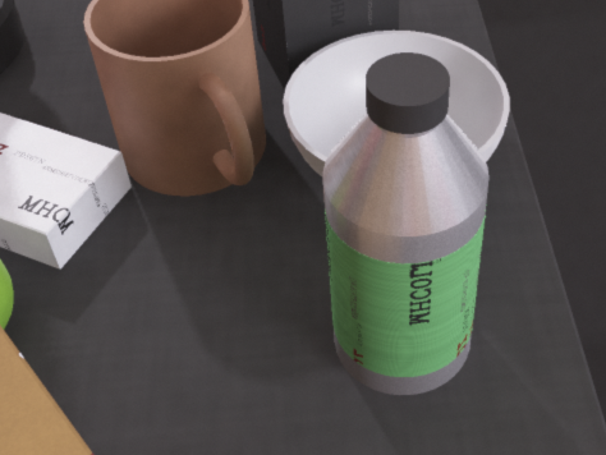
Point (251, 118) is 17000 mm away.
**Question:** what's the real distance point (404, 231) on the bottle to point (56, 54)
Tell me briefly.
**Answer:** About 350 mm.

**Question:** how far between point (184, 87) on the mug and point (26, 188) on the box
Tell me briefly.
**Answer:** About 100 mm, straight-line.

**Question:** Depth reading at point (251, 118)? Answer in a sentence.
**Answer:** About 496 mm, going by the photo. Is 17000 mm a typo?

